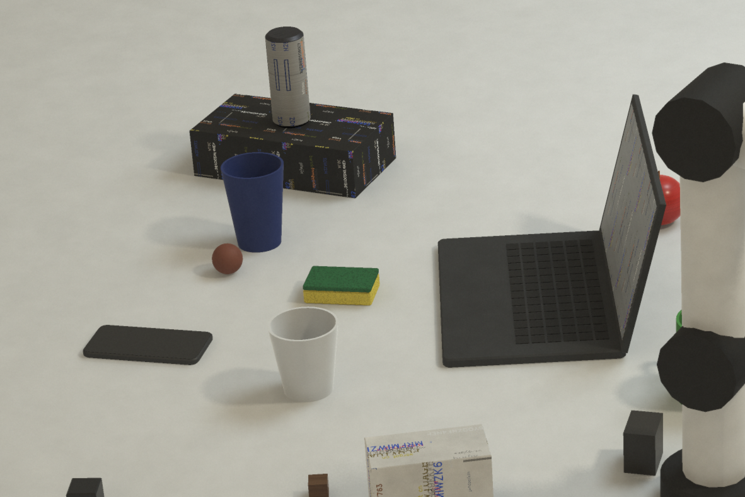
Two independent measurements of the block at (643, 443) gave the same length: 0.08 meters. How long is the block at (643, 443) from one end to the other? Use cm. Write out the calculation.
Real size = 8.0 cm (from the question)
No estimate is needed, so the answer is 8.0 cm.
